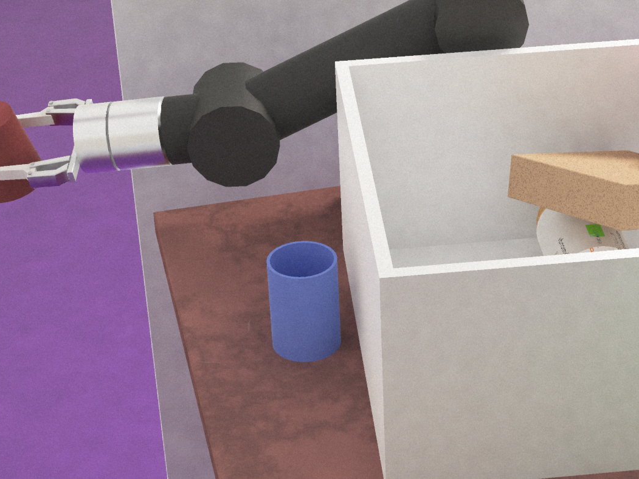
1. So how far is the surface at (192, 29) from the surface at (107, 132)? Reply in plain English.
Straight line: 0.23 m.
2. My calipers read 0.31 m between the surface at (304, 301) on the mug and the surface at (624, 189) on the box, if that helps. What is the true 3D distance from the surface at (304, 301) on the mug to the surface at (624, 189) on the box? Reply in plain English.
I'll go with the given 0.31 m.
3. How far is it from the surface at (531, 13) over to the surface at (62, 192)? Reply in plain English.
Straight line: 1.94 m.
